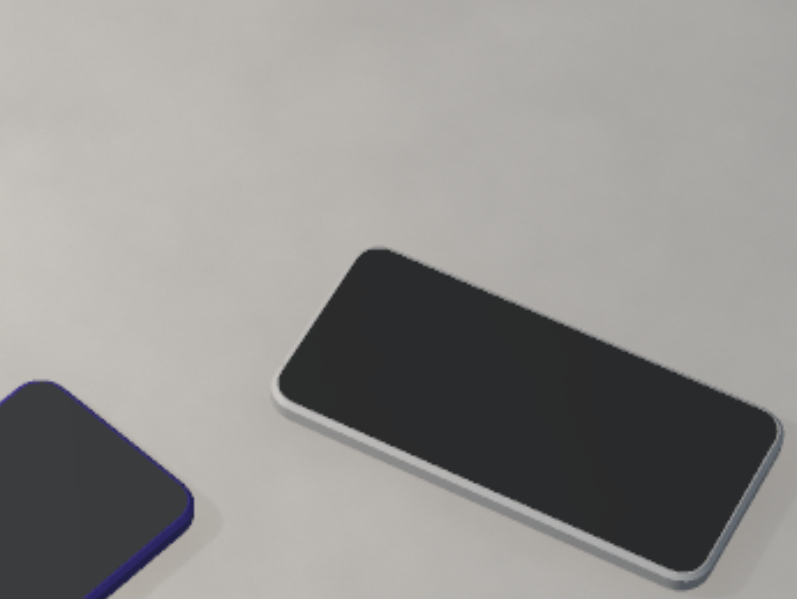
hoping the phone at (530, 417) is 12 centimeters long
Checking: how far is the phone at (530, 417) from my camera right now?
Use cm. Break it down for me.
Physical size ~ 14.2 cm
Endpoints: (312, 318), (745, 511)
Apparent size = sqrt((745 - 312)**2 + (511 - 318)**2) = 474 px
Focal length ~ 4030 px
Depth = focal length * physical size / apparent size = 4030 * 14.2 / 474 = 120.7 cm
